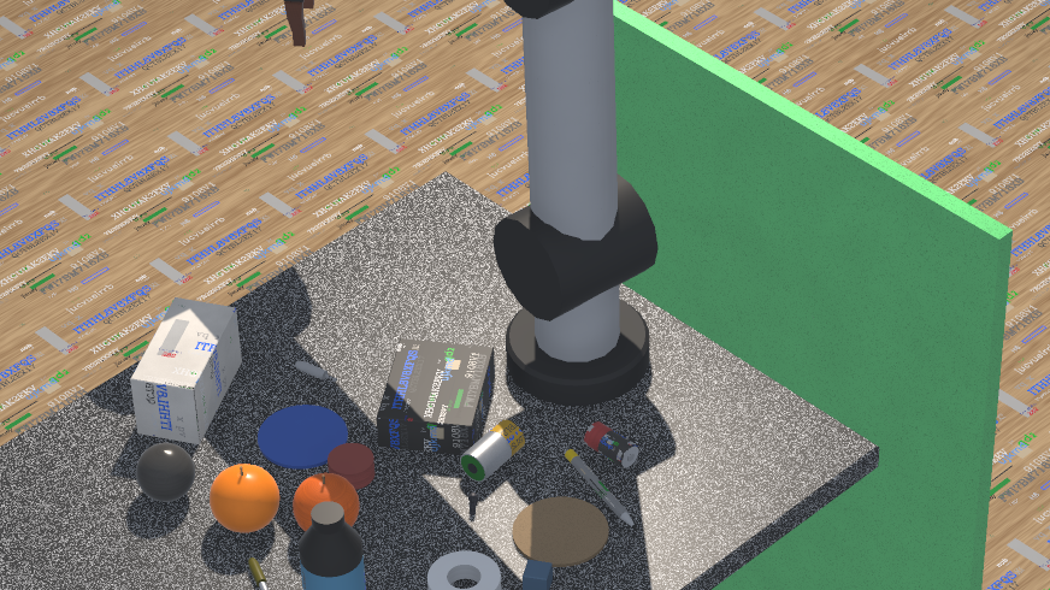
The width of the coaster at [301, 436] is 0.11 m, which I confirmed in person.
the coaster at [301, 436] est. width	0.11 m
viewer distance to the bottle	4.09 m
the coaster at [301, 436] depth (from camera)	4.4 m
